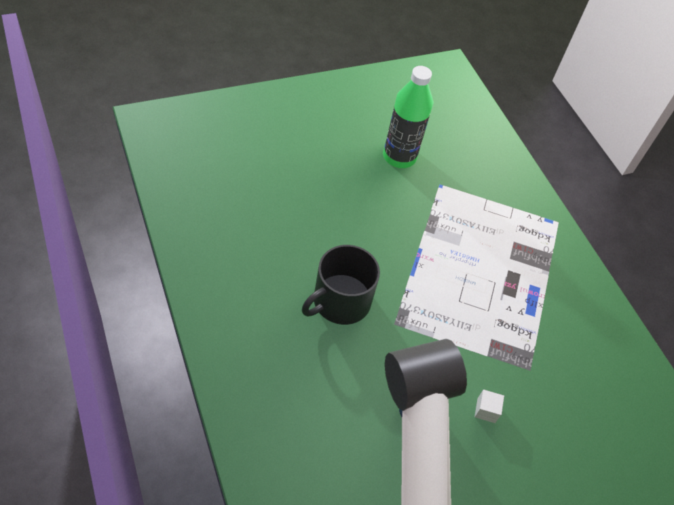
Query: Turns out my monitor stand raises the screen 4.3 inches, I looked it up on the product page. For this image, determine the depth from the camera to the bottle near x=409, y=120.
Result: 48 inches
